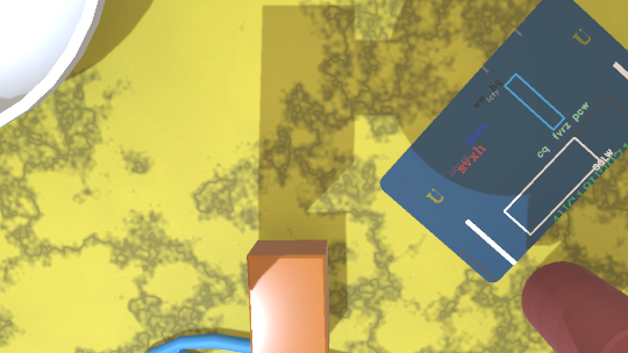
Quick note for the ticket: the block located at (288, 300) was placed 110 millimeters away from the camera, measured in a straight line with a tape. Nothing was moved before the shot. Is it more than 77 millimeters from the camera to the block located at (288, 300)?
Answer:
Yes.
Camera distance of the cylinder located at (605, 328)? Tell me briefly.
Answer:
Along the camera's viewing axis, the cylinder located at (605, 328) is 87 millimeters out.
